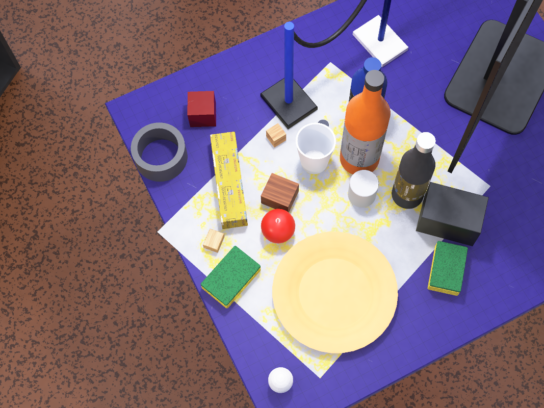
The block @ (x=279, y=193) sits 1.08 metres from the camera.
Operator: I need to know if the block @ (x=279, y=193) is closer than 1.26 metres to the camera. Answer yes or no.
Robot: Yes
